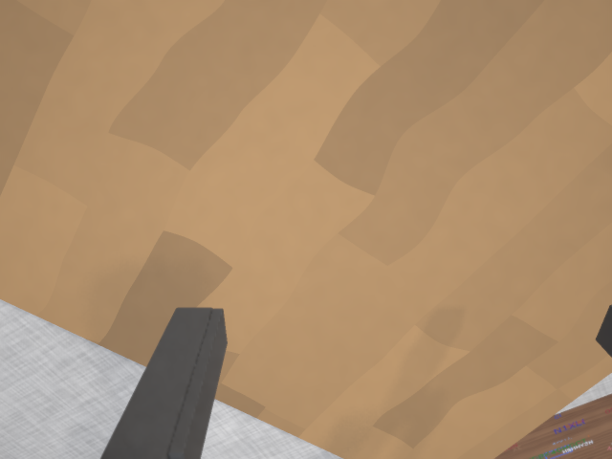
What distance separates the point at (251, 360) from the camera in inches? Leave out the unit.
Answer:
7
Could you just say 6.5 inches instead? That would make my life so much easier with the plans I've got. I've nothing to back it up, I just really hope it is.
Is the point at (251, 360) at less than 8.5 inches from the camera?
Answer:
yes
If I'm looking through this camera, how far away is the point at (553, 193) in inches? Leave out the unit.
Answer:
5.8
